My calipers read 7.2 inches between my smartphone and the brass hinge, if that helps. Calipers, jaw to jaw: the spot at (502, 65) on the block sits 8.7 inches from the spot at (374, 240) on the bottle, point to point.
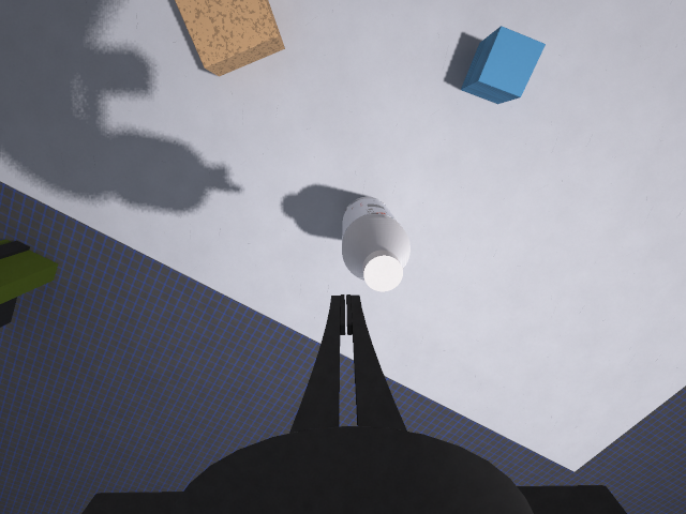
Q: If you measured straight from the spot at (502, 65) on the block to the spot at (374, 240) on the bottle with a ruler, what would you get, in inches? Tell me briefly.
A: Based on your figure, 8.7 inches.
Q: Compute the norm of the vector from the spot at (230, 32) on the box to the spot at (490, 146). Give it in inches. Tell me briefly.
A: 12.2 inches
